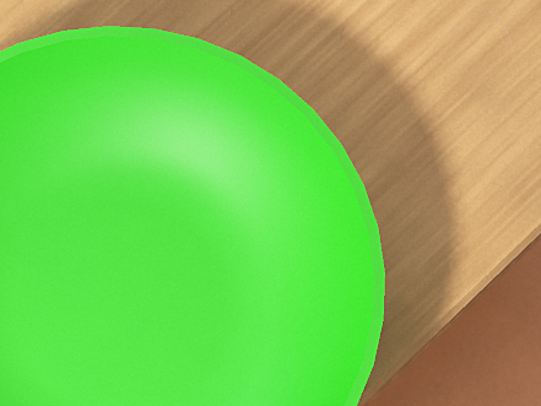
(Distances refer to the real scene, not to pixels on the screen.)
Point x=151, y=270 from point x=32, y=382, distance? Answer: 4.6 cm.
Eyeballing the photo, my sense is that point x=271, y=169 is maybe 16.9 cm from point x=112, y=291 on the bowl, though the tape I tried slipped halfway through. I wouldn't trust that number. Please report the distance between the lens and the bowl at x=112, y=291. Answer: 44.3 cm.
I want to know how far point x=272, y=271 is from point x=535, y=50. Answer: 10.6 cm.
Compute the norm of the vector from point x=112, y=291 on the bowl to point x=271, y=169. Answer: 5.7 cm.
